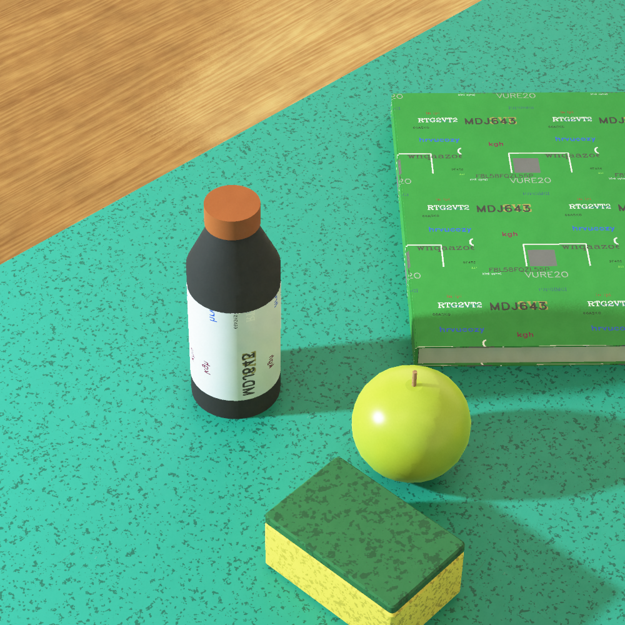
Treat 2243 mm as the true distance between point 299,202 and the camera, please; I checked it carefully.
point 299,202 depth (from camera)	2243 mm
